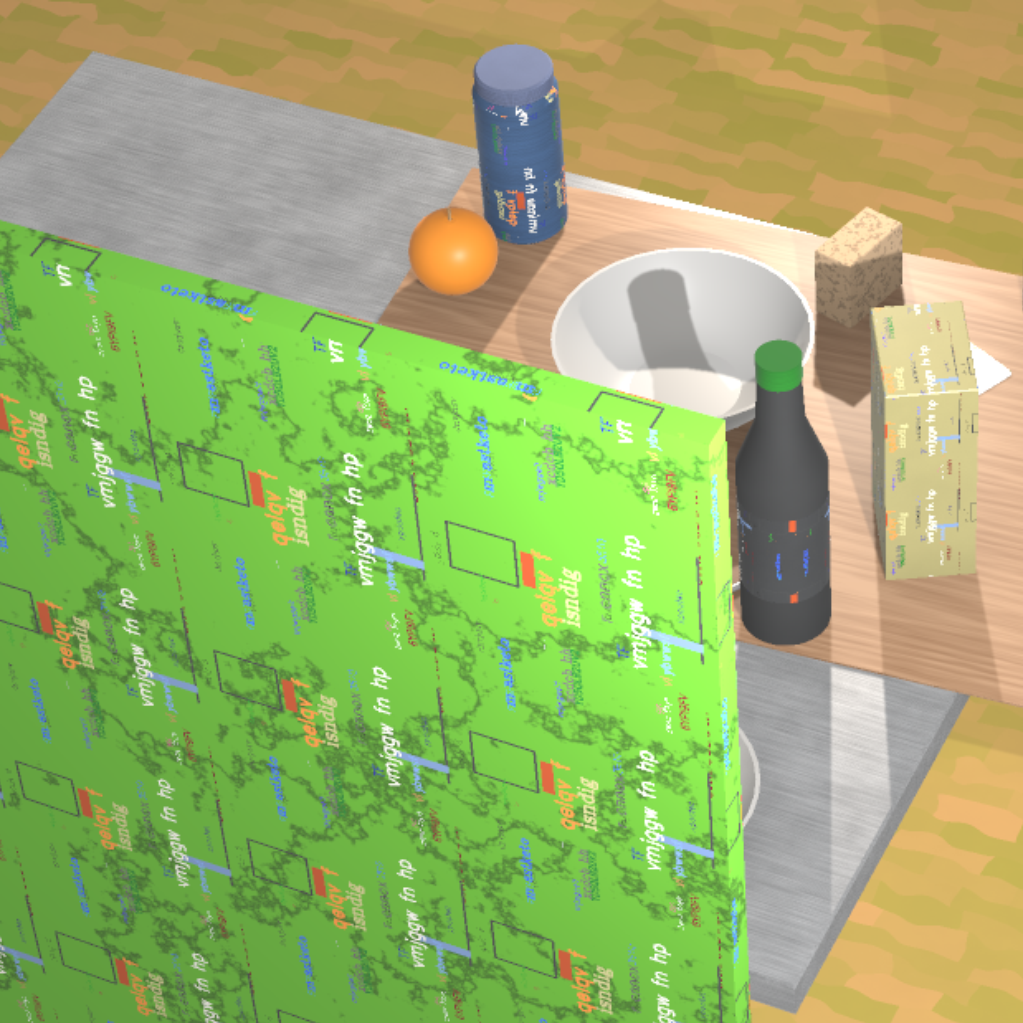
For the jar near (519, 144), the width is 0.2 ft.
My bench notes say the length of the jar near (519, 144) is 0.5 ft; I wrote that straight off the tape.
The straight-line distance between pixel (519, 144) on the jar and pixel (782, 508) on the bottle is 1.5 ft.
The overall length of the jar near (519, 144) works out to 0.5 ft.
